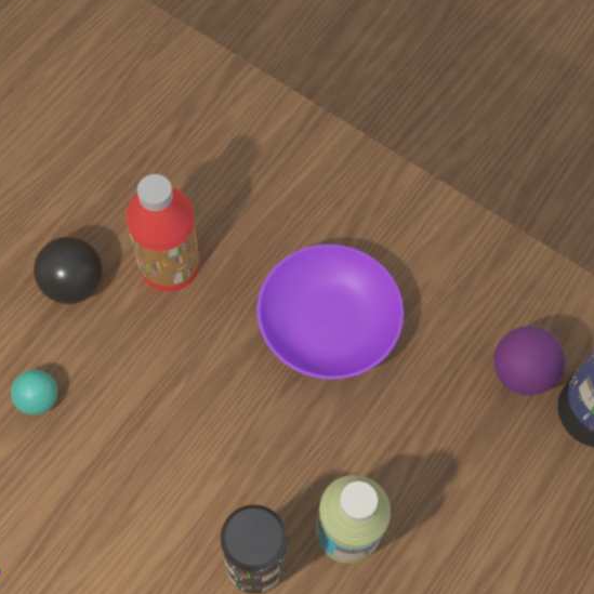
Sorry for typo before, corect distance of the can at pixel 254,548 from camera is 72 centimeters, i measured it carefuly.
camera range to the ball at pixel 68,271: 87.4 centimeters
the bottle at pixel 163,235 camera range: 83.9 centimeters
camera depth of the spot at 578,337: 92.3 centimeters
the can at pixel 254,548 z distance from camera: 72 centimeters
